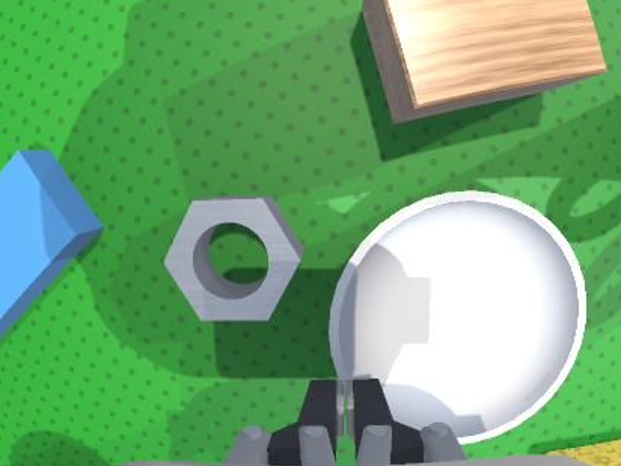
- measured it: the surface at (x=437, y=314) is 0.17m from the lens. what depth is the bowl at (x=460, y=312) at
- It's 0.17m away.
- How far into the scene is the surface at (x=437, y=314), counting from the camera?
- It's 0.17m away.
